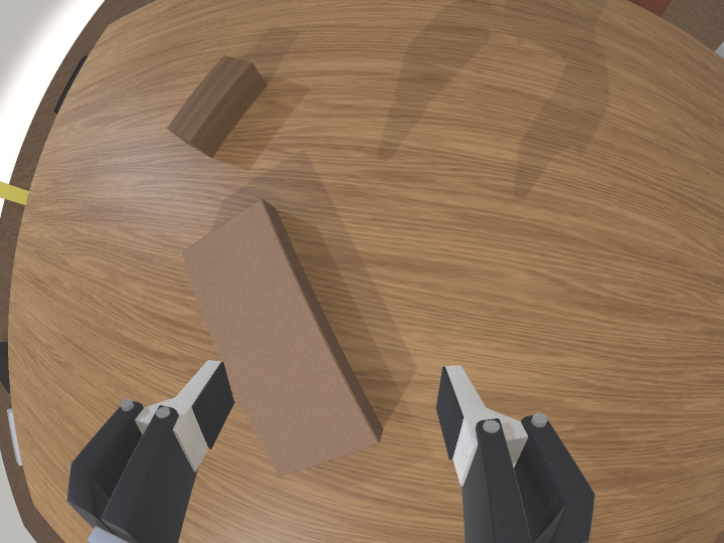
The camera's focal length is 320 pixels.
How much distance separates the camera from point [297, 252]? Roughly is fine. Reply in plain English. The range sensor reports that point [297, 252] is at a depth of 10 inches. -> Point [297, 252] sits 10 inches from the camera.
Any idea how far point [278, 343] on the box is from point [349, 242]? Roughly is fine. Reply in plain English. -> The direct distance between point [278, 343] on the box and point [349, 242] works out to 4 inches.
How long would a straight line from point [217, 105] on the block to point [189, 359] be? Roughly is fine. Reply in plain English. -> The vector from point [217, 105] on the block to point [189, 359] has a length of 9 inches.
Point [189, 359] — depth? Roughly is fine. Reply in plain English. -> The distance from the camera to point [189, 359] is 10 inches.
